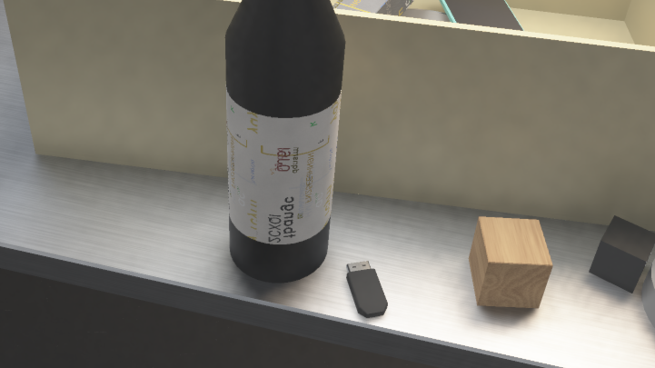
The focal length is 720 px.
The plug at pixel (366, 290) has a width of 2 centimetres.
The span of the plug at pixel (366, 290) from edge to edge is 2 centimetres.
